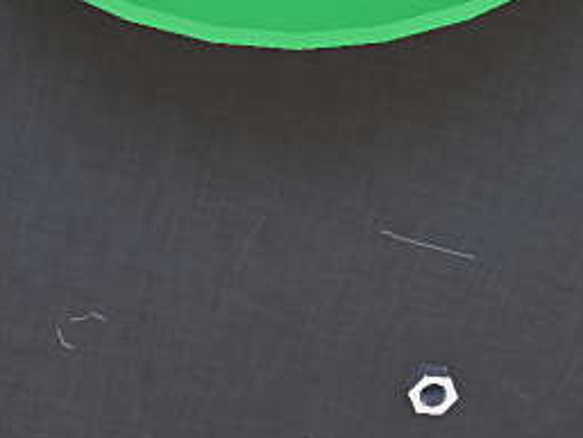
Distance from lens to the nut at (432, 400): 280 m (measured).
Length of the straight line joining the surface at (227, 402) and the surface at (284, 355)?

They're about 24 millimeters apart.

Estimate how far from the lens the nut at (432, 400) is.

It looks closer to 284 millimeters, so I'd double-check that 280 m.

